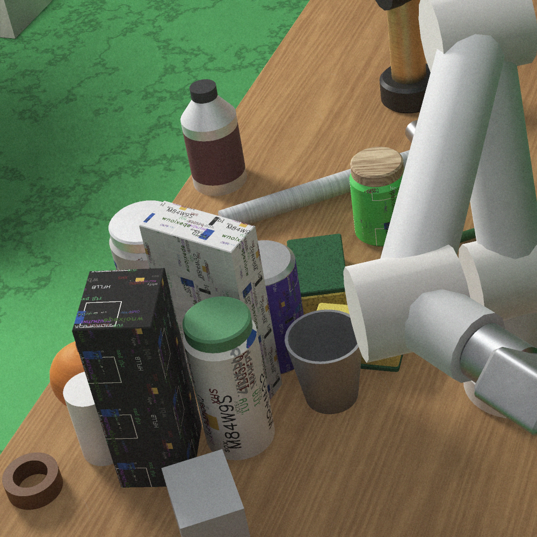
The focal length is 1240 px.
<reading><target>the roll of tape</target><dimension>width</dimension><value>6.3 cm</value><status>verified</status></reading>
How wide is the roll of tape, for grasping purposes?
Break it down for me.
Real size = 6.3 cm, as given
Answer: 6.3 cm
